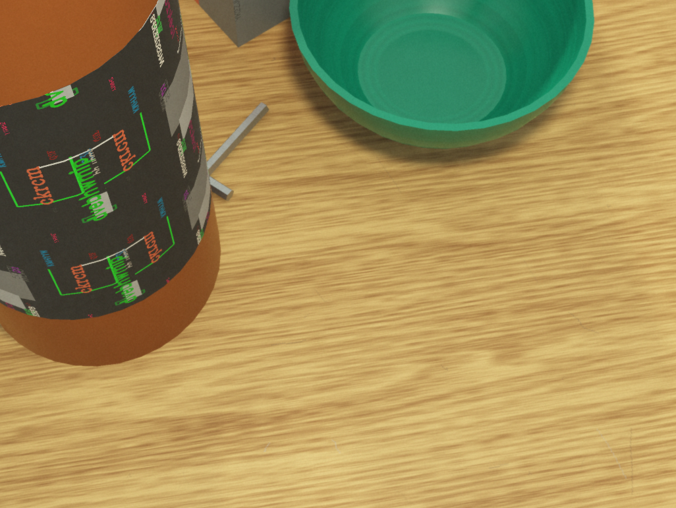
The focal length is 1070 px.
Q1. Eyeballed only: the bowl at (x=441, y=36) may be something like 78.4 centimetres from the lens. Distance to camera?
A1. It's roughly 44.5 centimetres from the lens.

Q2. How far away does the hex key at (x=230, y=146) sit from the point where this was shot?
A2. The camera is 41.9 centimetres from the hex key at (x=230, y=146).

